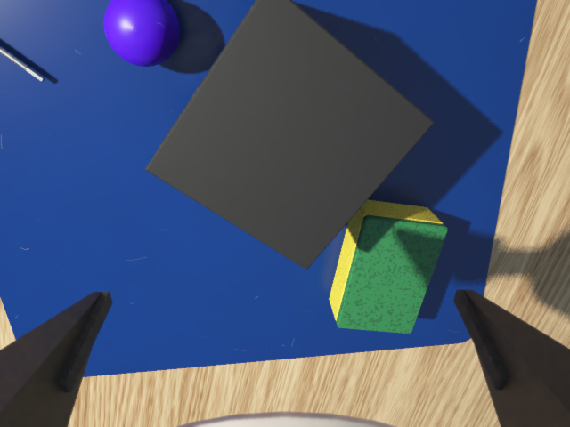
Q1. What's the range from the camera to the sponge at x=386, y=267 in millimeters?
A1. 304

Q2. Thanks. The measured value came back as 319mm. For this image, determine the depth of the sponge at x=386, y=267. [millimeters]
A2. 319

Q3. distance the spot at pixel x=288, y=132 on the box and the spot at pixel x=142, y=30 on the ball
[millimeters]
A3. 100

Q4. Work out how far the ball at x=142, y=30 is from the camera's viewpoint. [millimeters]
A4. 238

